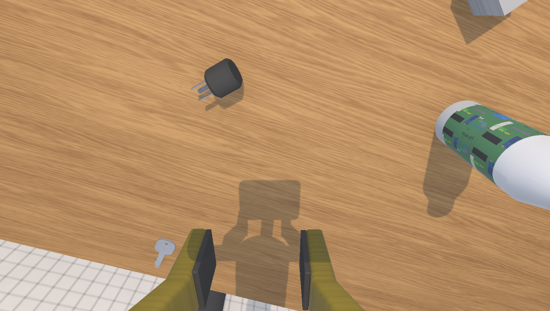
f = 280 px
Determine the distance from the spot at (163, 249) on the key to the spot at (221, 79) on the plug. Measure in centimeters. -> Somewhere around 27.1 centimeters.
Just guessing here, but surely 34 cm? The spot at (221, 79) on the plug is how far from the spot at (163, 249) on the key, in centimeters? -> 27.1 centimeters
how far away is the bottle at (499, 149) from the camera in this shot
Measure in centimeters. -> It's about 21.5 centimeters away.
